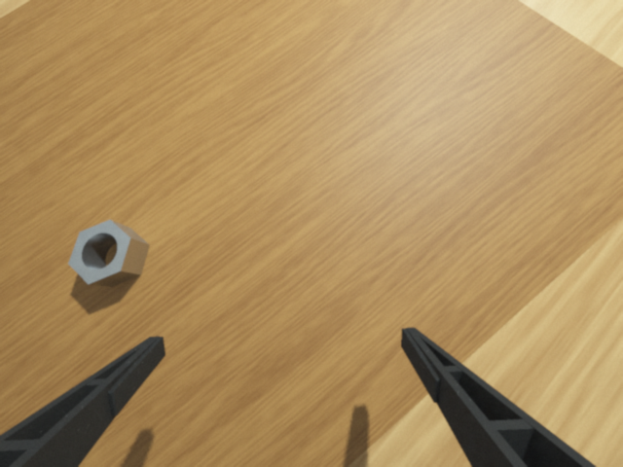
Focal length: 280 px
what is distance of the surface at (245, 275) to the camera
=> 16.3 cm
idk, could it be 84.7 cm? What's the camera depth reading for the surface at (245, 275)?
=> 16.3 cm
